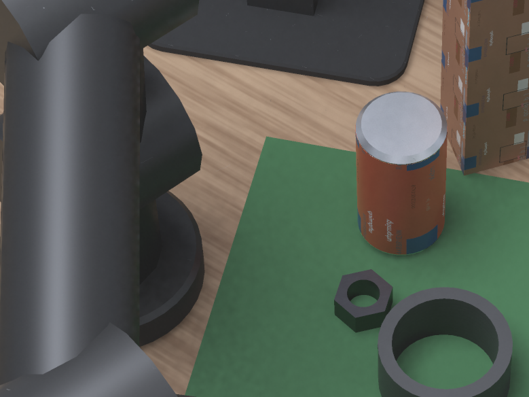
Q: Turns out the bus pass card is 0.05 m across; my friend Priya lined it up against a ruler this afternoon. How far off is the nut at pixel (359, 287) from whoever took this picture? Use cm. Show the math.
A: True size ~ 4.2 cm
Edge pixels: (334, 300), (392, 300)
Size in pixels = 392 - 334 = 58 px
Focal length ~ 2340 px
Depth = focal length * true size / size in pixels = 2340 * 4.2 / 58 = 169.4 cm
